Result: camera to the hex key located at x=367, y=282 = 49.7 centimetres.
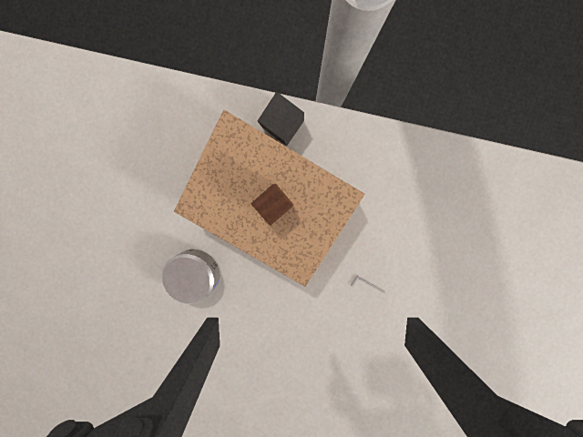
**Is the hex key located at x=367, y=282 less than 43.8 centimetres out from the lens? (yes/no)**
No

